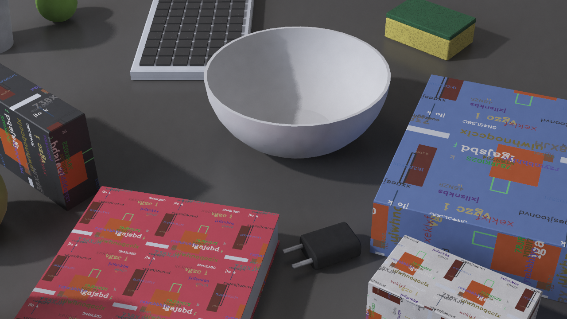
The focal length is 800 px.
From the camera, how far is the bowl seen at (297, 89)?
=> Around 0.863 m.
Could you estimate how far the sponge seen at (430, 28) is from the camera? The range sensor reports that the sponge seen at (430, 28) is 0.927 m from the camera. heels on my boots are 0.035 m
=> 0.927 m.
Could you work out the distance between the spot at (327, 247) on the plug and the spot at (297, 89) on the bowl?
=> Around 0.247 m.
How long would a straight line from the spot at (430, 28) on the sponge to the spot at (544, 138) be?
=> Around 0.259 m.
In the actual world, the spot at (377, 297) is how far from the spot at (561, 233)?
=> Around 0.154 m.
